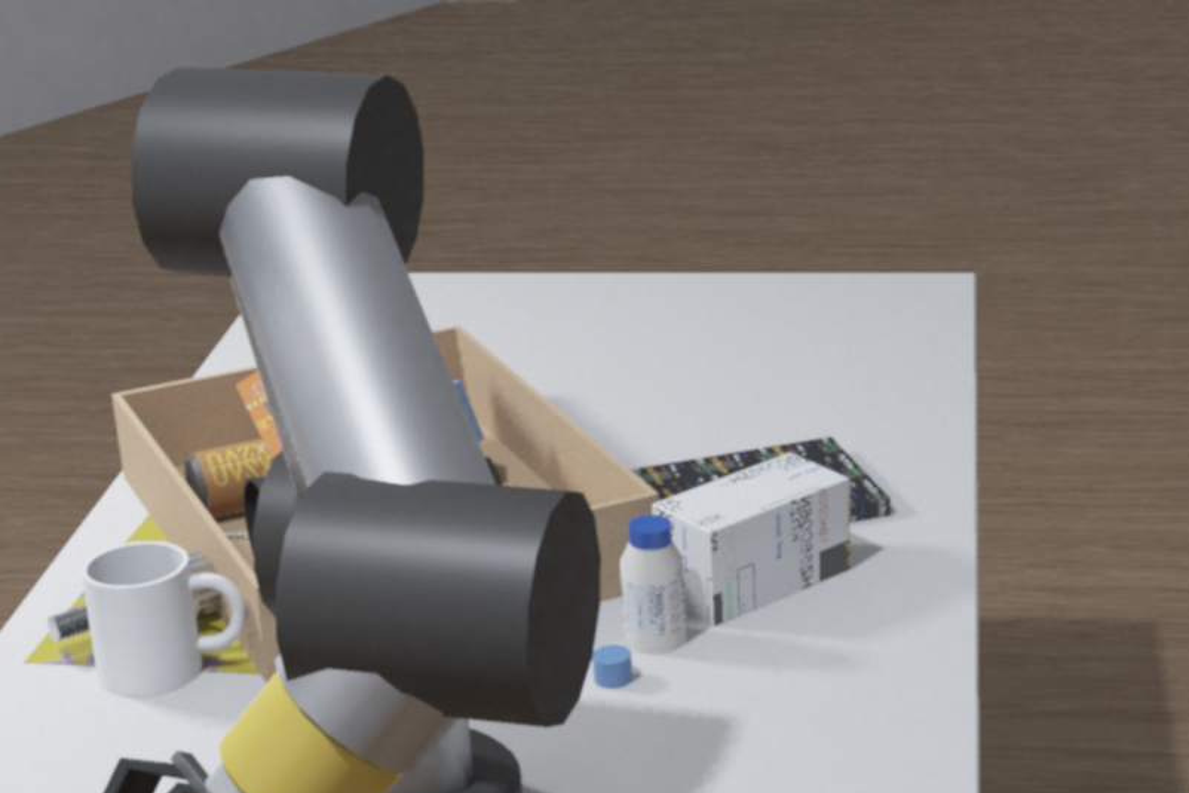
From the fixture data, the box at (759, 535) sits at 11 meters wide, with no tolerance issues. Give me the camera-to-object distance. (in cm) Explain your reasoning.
11 meters can't be right, so I'll go by the picture.
Real size ~ 9.5 cm
Endpoints: (740, 473), (786, 595)
Apparent size = sqrt((786 - 740)**2 + (595 - 473)**2) = 130 px
Focal length ~ 2470 px
Depth = focal length * real size / apparent size = 2470 * 9.5 / 130 = 180.5 cm
